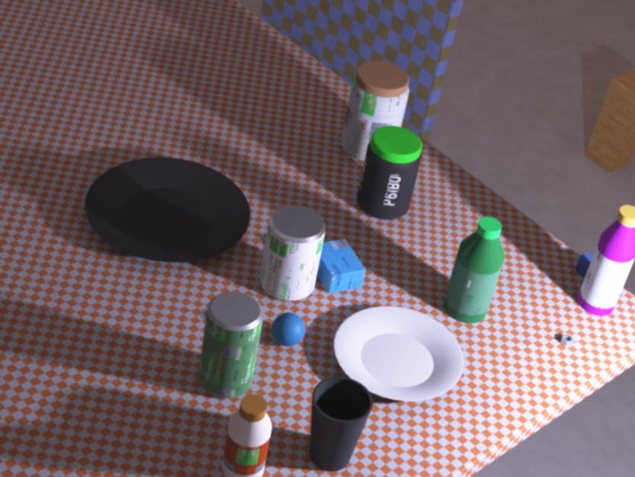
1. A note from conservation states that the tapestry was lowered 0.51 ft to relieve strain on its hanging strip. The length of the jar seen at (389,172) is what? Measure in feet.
about 0.4 ft
